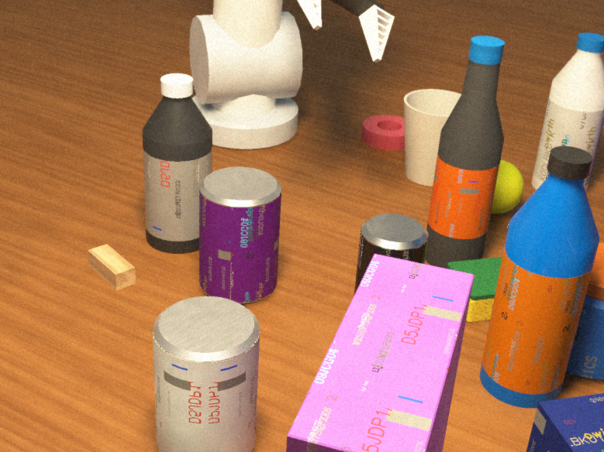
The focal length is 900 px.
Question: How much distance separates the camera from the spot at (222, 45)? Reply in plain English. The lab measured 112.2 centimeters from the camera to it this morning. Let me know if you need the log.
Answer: The distance from the camera to the spot at (222, 45) is 112.2 centimeters.

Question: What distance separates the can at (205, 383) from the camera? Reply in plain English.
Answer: The range from the camera to the can at (205, 383) is 63.1 centimeters.

